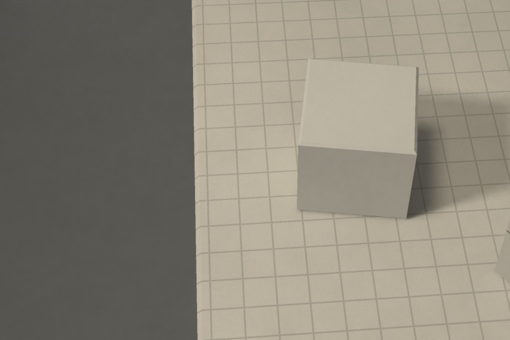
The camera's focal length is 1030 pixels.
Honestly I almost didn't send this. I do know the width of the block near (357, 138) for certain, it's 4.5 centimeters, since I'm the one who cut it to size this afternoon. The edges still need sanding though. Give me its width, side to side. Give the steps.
Real size = 4.5 cm (as stated)
There's nothing to calculate: the width is 4.5 cm.
